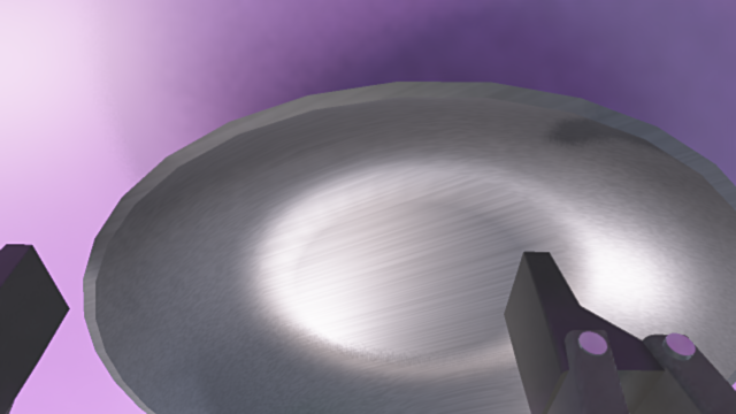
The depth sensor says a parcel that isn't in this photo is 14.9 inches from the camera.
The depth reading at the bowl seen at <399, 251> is 6.2 inches.
